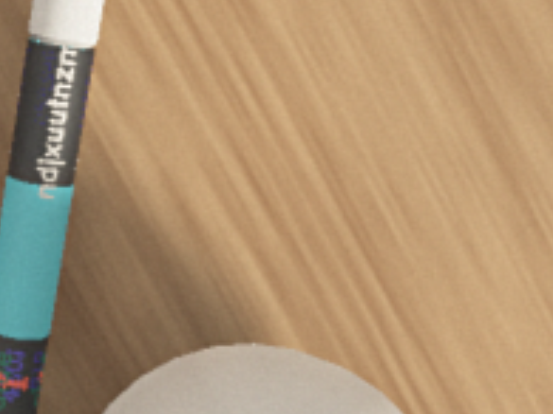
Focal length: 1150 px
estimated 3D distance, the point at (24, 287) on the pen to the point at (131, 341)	0.024 metres
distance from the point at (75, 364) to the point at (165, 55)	0.053 metres
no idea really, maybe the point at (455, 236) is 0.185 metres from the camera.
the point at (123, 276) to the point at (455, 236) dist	0.054 metres
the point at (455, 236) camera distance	0.195 metres
